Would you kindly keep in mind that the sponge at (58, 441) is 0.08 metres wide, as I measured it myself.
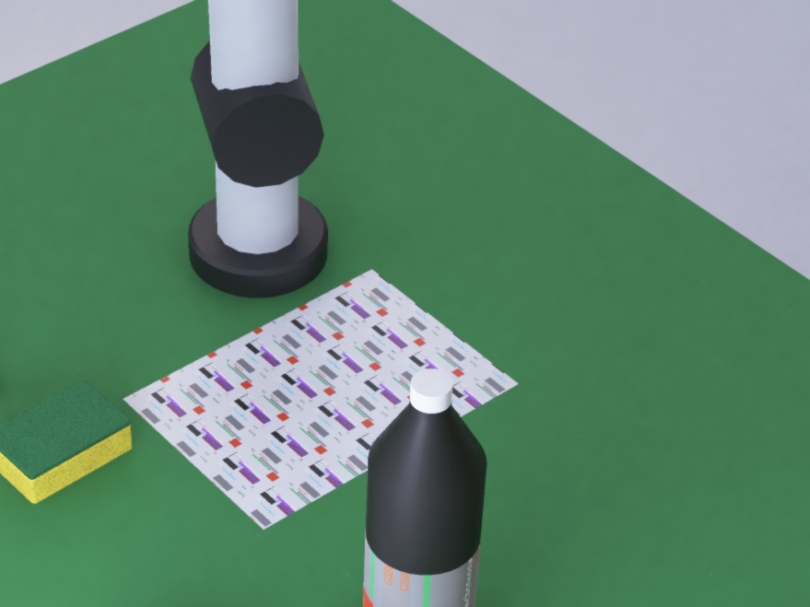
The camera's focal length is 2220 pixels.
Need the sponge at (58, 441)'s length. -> The overall length of the sponge at (58, 441) works out to 0.12 metres.
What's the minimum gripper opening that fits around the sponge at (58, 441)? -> The sponge at (58, 441) measures 0.08 metres across.
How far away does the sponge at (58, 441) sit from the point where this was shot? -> The distance between the lens and the sponge at (58, 441) is 1.99 metres.
